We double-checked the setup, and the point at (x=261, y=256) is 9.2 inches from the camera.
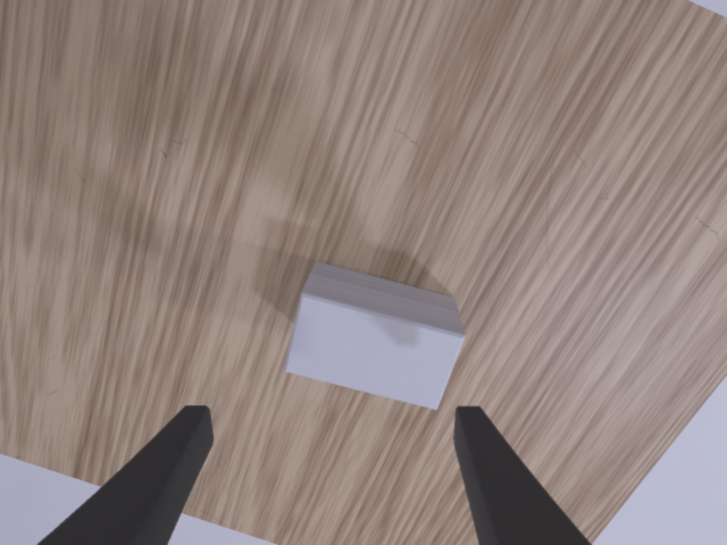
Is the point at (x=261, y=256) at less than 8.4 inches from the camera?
no
